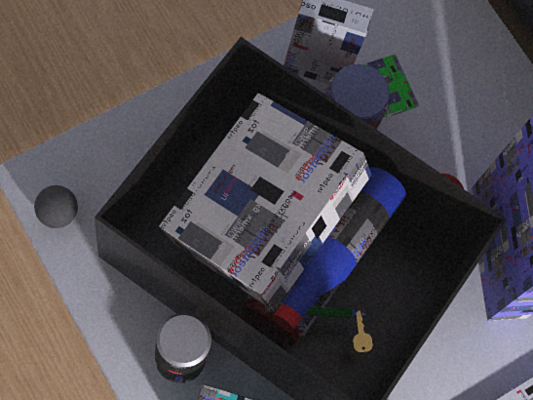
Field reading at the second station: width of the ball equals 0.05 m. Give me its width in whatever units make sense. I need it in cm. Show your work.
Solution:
Actual size ≈ 5.0 cm (given)
There's nothing to calculate: the width is 5.0 cm.
